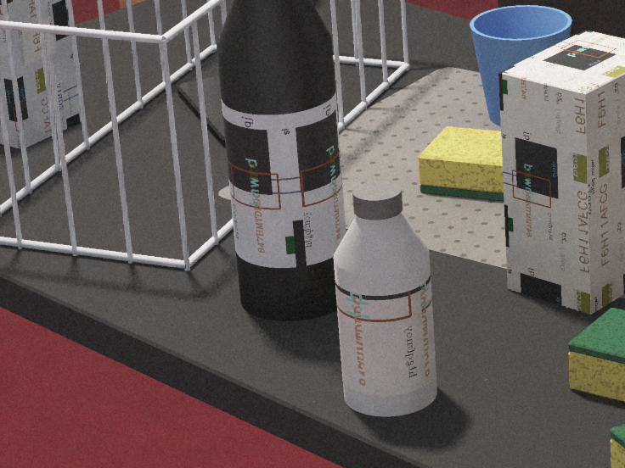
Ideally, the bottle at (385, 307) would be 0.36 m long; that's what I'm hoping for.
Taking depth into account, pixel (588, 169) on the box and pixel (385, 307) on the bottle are 0.19 m apart.
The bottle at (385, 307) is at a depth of 1.52 m.
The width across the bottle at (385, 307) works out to 0.06 m.
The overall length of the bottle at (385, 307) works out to 0.15 m.
